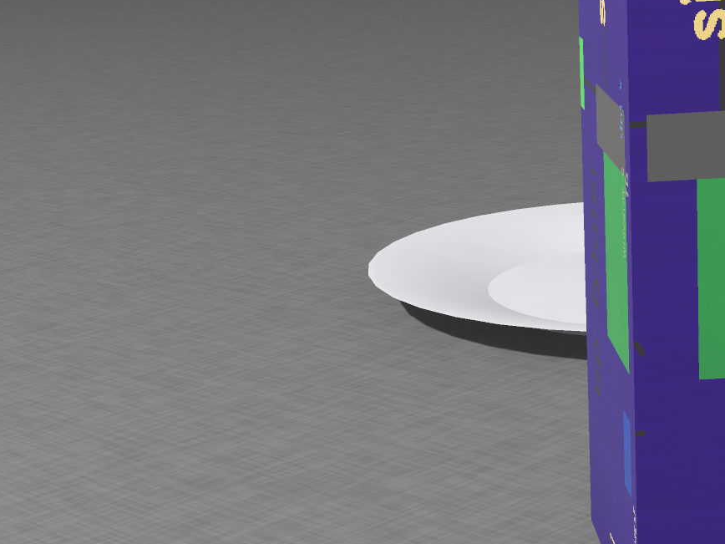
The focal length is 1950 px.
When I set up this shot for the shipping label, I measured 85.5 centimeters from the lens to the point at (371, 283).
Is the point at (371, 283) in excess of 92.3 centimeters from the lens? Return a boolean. false
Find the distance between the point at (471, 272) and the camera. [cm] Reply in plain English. It's 83.9 centimeters away.
